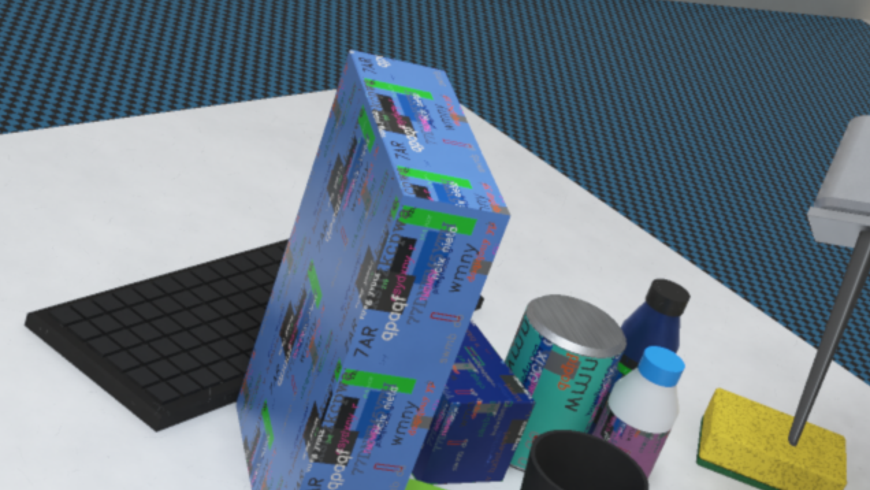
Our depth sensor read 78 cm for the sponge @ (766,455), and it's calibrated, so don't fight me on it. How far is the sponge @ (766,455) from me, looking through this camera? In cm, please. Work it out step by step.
Distance from the camera = 78.0 cm, as given
There's nothing to calculate: the depth is 78.0 cm.
